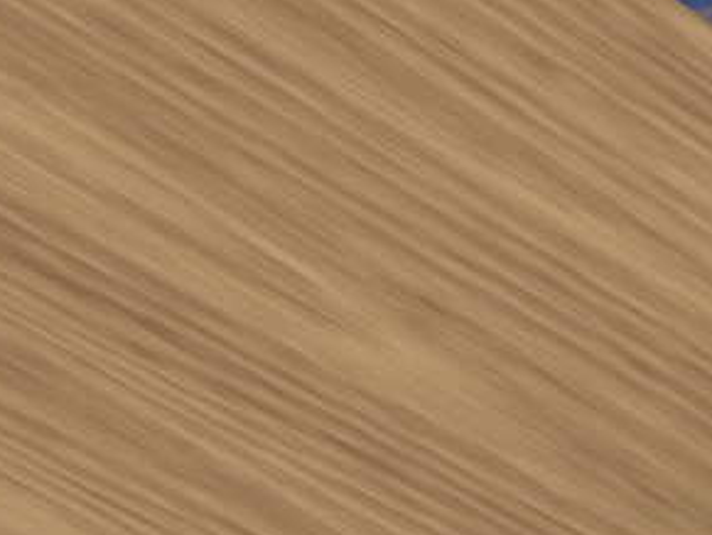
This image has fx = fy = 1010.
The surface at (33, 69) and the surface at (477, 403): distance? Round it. I get 17 cm.
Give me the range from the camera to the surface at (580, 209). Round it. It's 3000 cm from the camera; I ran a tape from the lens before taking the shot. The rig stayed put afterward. I think there's been a mix-up: it looks like 32 cm, not 3000 cm.
